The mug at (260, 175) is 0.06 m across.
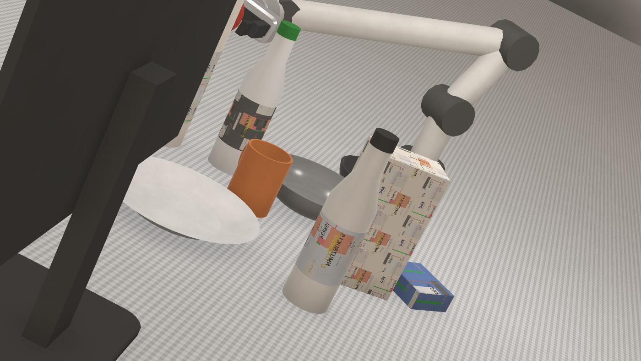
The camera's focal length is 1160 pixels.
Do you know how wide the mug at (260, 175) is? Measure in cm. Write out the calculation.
Physical span ≈ 6.0 cm (given)
So the width is 6.0 cm.
